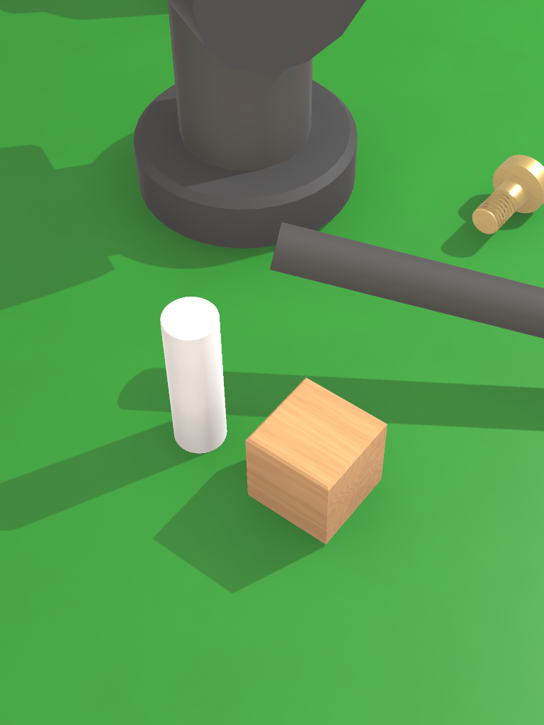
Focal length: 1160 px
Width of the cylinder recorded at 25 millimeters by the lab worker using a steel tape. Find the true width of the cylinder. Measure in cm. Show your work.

Actual span = 2.5 cm (from the question)
There's nothing to calculate: the width is 2.5 cm.
